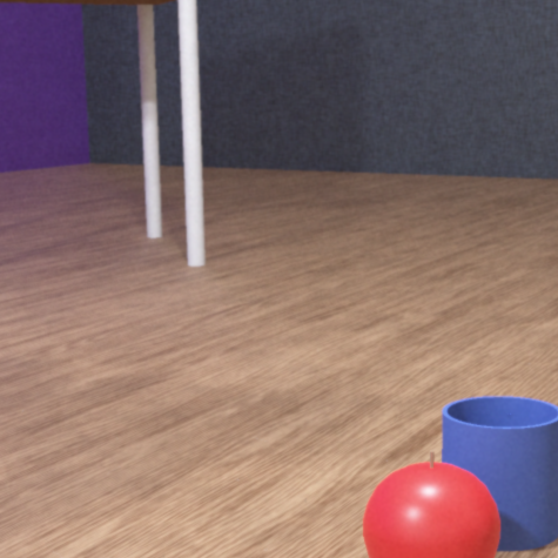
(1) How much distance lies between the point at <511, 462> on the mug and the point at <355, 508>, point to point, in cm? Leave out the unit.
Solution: 14.6
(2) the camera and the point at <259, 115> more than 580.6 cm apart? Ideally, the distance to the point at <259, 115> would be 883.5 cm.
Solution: no
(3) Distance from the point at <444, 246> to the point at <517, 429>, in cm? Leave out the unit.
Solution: 145.8
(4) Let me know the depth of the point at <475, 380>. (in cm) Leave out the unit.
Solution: 124.1
